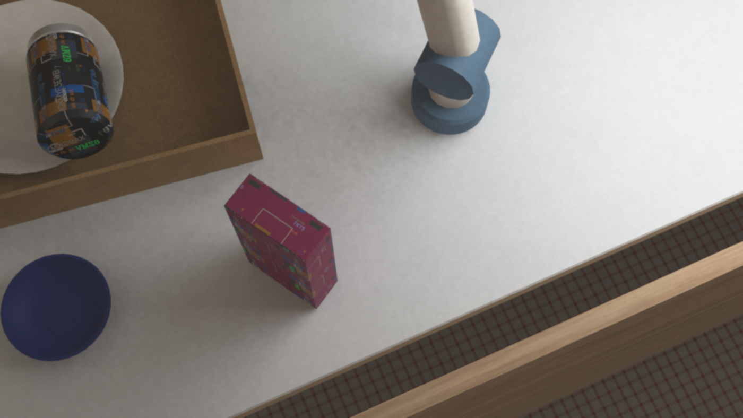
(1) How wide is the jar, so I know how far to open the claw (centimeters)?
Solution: Around 7.5cm.
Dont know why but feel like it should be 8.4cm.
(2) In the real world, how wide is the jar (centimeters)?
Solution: Around 7.5cm.
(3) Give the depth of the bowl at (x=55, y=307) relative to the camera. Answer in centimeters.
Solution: Around 102.1cm.
